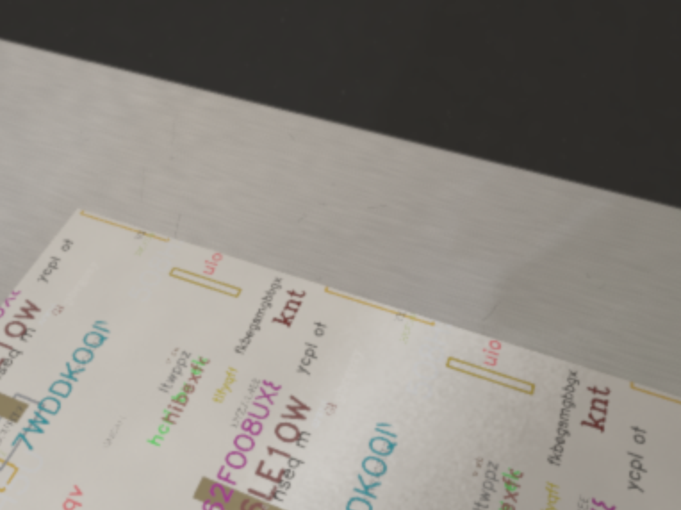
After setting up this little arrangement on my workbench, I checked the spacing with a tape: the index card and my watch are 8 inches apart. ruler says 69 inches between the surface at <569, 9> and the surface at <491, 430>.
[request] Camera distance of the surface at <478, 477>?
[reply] roughly 8.5 inches
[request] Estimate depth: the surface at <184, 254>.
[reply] roughly 10.6 inches
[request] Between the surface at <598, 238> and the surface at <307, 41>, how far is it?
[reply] roughly 58.6 inches
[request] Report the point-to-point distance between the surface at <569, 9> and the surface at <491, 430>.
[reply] 69 inches
